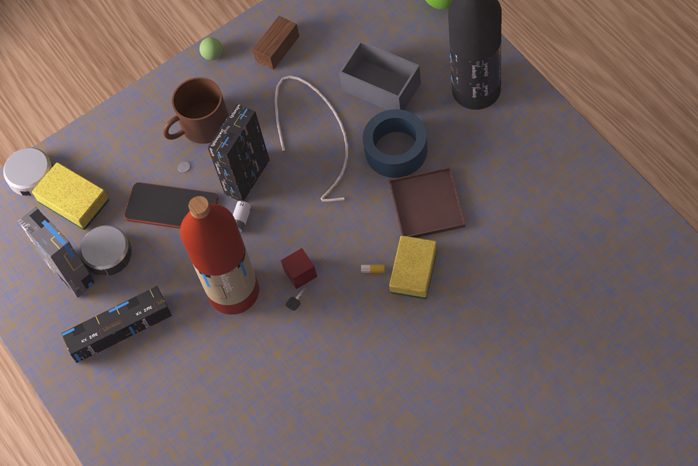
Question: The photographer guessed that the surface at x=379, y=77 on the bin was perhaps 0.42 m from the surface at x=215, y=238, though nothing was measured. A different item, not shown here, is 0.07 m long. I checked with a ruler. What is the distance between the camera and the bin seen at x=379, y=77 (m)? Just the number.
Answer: 2.47

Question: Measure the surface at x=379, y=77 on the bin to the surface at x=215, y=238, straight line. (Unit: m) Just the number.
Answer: 0.56

